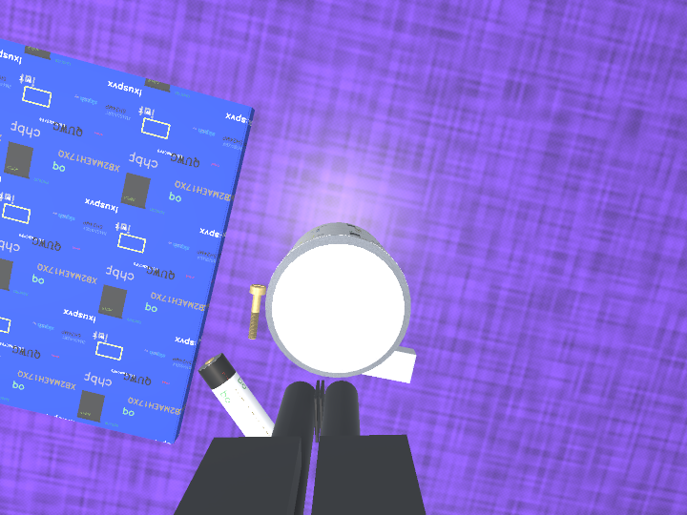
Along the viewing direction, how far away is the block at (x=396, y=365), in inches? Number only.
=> 13.6
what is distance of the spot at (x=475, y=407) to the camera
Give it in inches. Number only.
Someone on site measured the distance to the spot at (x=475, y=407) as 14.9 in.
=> 14.9
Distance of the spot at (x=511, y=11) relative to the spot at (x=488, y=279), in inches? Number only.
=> 7.5
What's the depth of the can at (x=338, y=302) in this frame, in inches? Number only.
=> 9.8
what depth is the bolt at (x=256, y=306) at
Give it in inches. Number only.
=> 14
